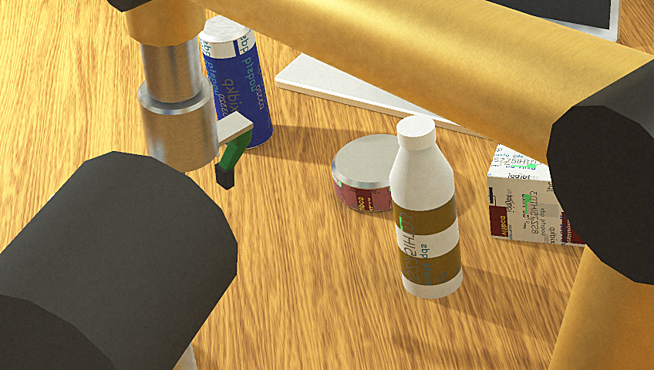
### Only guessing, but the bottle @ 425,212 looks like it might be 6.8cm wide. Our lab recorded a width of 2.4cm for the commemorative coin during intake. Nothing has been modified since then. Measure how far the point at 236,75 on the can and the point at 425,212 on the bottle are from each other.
30cm or so.

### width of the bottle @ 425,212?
Probably around 5.1cm.

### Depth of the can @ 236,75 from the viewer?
It's 116cm away.

